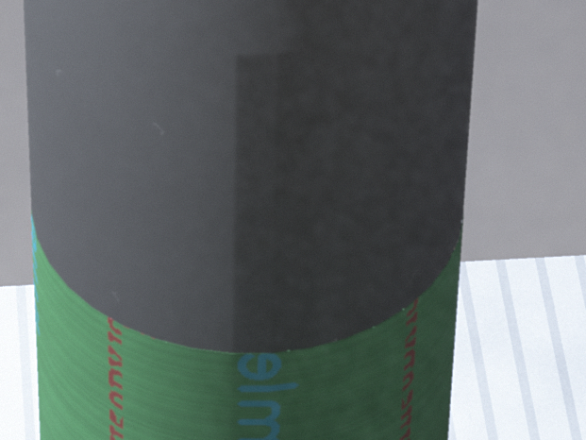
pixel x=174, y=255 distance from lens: 73.2 centimetres
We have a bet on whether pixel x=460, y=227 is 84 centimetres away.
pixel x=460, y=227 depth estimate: 77.4 centimetres
